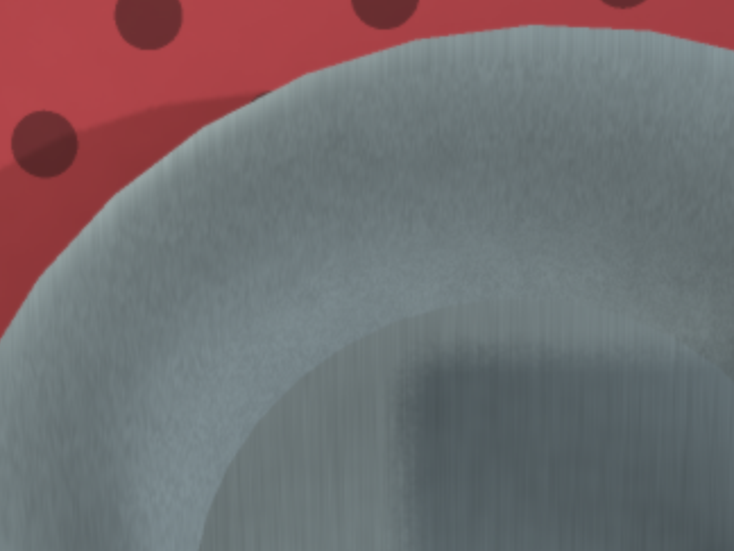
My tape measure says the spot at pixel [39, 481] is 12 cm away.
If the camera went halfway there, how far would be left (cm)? 6 cm.
